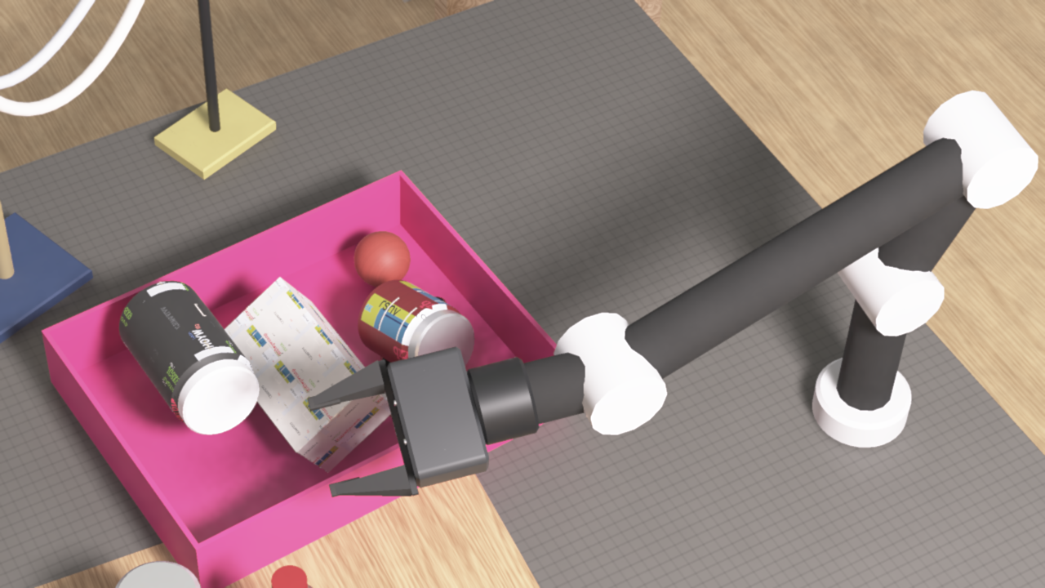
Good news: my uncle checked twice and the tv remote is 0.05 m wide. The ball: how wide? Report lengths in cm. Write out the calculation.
Distance from the camera ≈ 225.7 cm
Opposite edges: (354, 265), (408, 249)
Size in the image = sqrt((408 - 354)^2 + (265 - 249)^2) = 56 px
Focal length ≈ 2270 px
Actual size = distance from the camera * size in the image / focal length = 225.7 * 56 / 2270 = 5.6 cm
